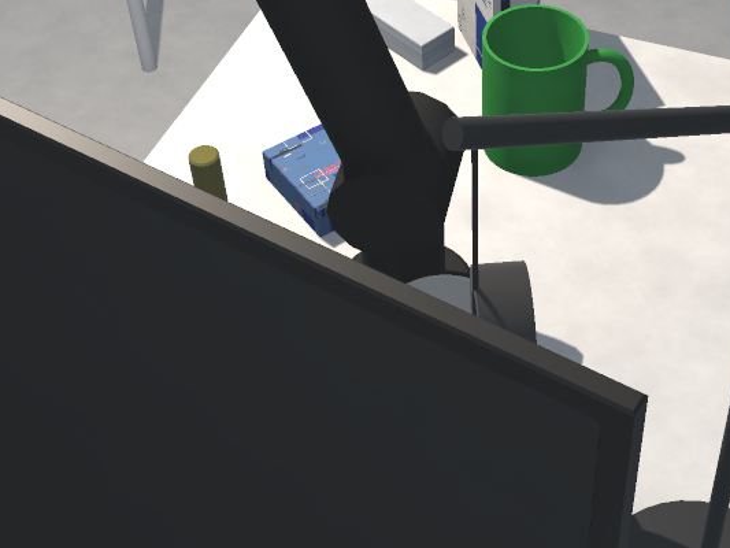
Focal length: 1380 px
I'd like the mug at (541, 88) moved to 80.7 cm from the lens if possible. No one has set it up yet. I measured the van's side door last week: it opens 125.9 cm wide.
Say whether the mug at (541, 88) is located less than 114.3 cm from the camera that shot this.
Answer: Yes
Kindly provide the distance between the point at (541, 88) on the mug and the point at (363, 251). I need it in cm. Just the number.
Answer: 21.3
